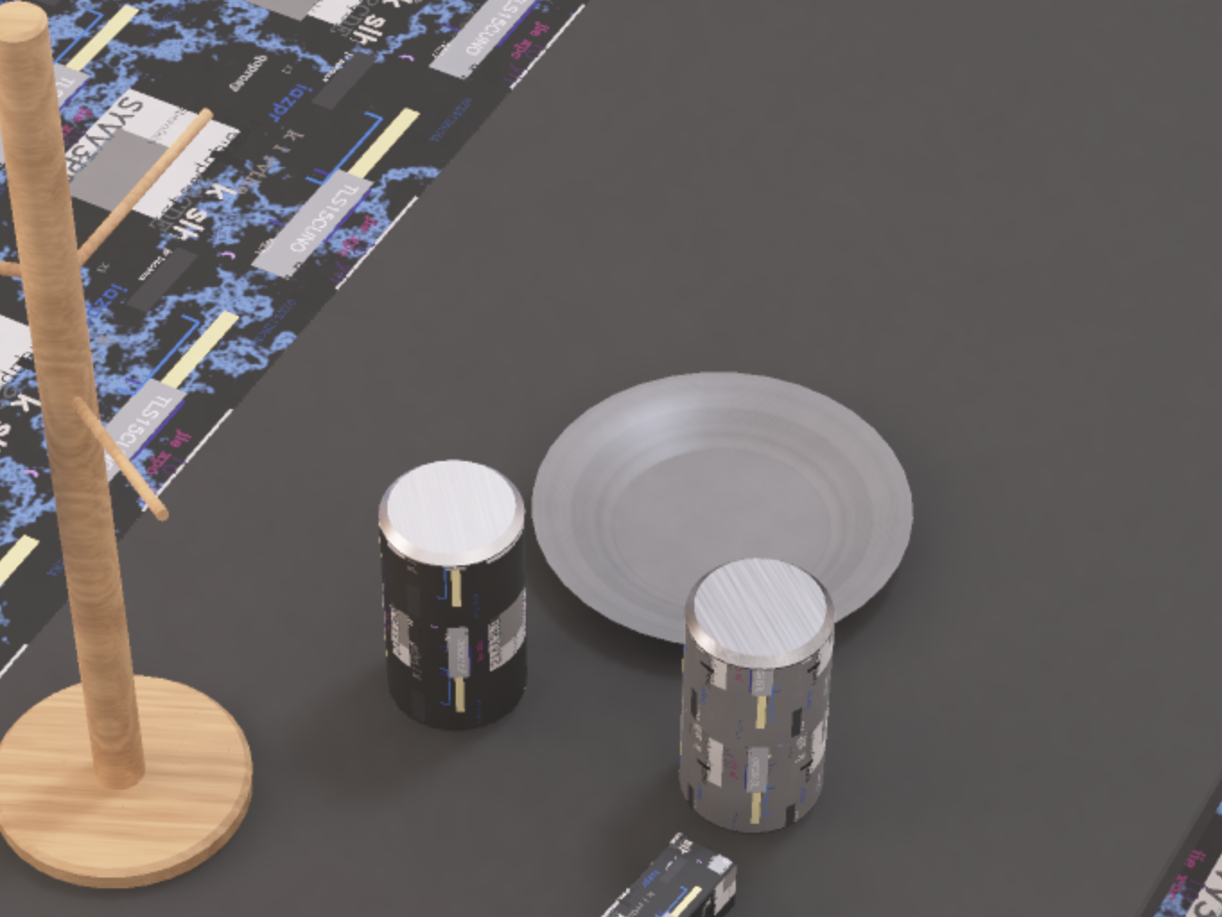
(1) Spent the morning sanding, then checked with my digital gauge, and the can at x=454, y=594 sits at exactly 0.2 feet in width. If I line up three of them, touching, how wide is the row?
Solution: 0.6 feet
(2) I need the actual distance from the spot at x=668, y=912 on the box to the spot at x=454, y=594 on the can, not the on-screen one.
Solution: 0.5 feet
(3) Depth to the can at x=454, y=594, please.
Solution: 5.4 feet
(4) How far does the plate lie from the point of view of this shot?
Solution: 5.9 feet
